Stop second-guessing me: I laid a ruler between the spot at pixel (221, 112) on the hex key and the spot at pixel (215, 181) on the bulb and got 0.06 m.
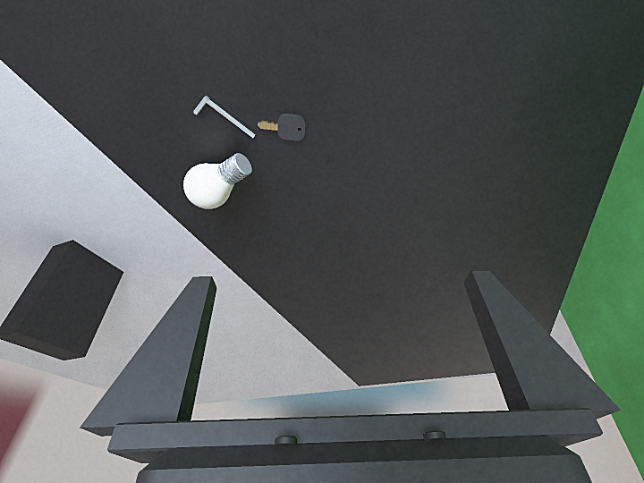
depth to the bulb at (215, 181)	0.3 m.
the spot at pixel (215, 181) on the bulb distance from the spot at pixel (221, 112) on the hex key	0.06 m.
